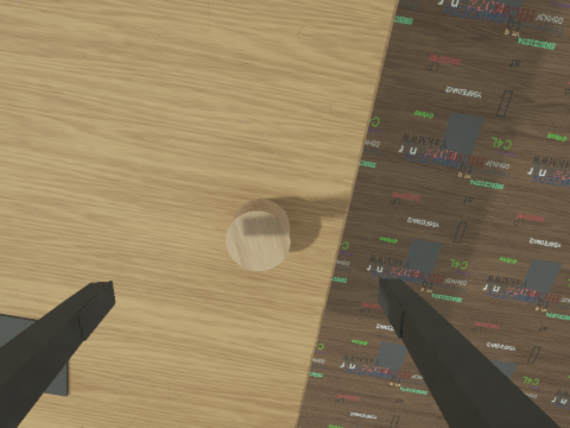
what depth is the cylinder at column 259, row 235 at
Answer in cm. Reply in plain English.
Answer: The scene depth at the cylinder at column 259, row 235 is 19 cm.
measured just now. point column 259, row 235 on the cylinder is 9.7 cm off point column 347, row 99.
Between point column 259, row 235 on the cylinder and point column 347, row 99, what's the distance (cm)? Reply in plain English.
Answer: Straight-line distance, point column 259, row 235 on the cylinder to point column 347, row 99: 9.7 cm.
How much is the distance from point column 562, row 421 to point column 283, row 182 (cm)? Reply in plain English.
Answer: Point column 562, row 421 and point column 283, row 182 are 163.9 cm apart.
